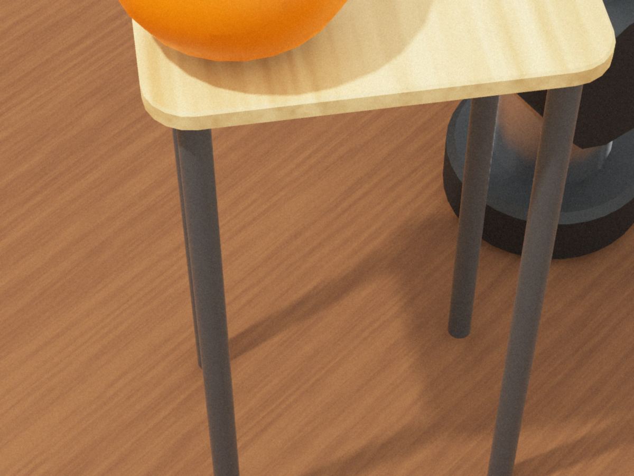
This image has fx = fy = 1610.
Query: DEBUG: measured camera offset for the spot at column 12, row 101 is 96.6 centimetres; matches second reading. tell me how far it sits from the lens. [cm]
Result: 96.6 centimetres.
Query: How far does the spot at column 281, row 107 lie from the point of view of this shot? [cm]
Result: 54.7 centimetres.
